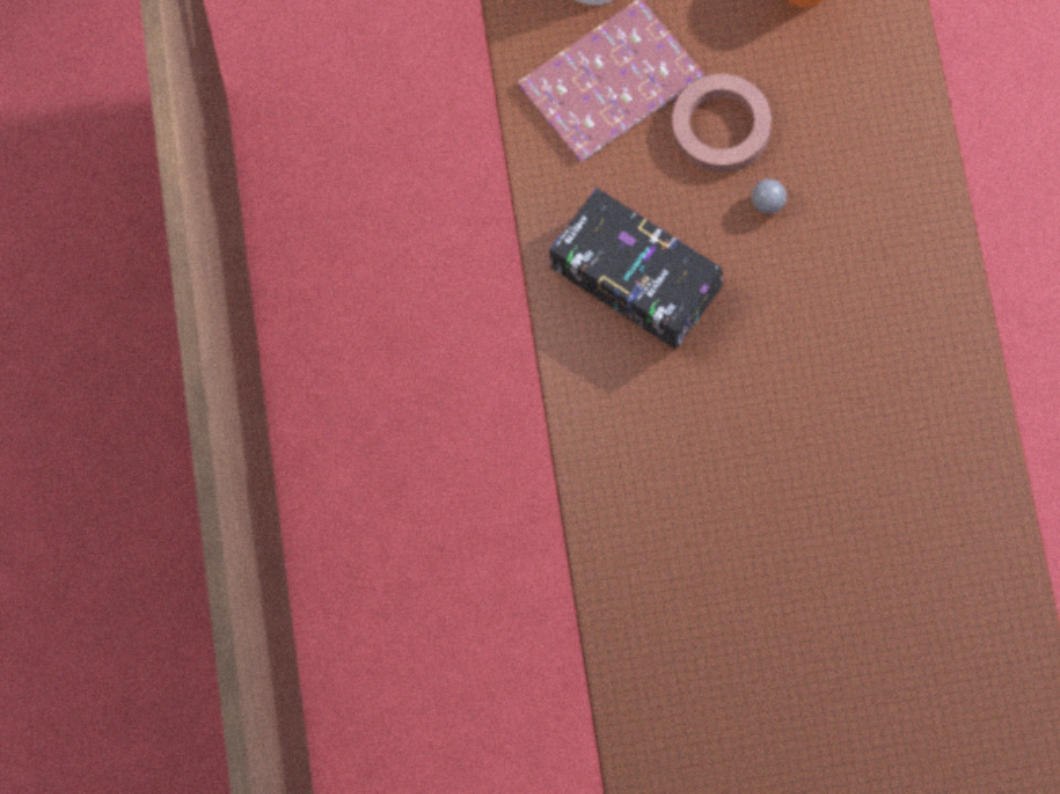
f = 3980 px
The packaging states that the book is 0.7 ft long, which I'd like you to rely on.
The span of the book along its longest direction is 0.7 ft.
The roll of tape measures 0.4 ft across.
